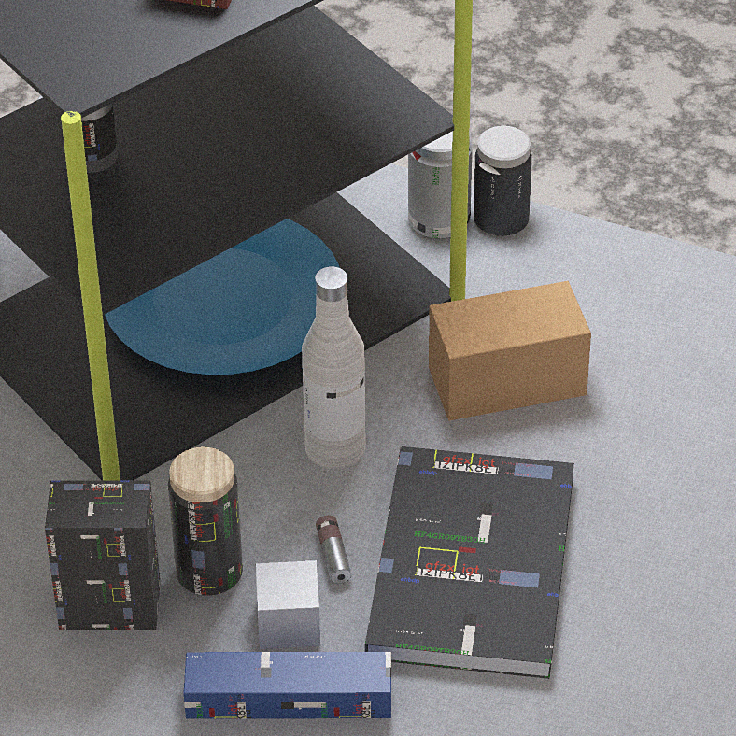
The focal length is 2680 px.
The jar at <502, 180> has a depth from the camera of 2.82 metres.
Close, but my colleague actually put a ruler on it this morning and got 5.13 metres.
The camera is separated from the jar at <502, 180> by 5.13 metres.
